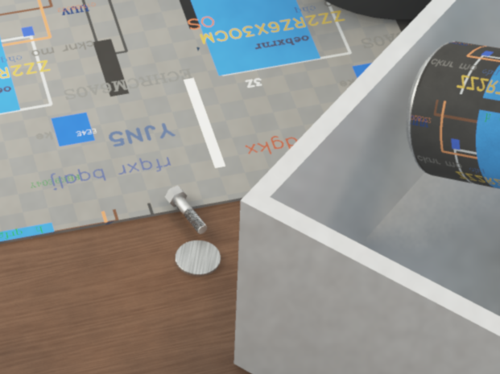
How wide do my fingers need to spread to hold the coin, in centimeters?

Just about 2.3cm.

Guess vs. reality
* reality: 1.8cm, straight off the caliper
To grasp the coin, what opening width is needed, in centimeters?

1.8cm wide.

